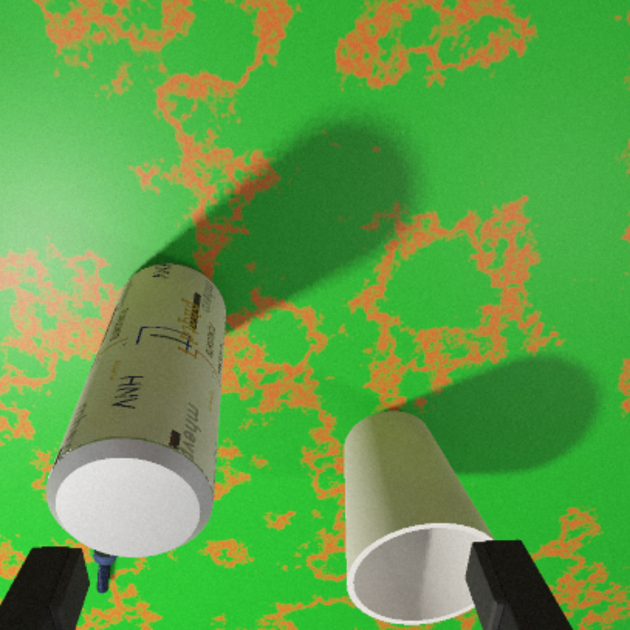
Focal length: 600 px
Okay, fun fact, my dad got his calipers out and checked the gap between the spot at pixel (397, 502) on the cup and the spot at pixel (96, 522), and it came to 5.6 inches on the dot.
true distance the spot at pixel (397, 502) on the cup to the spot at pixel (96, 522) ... 5.6 inches
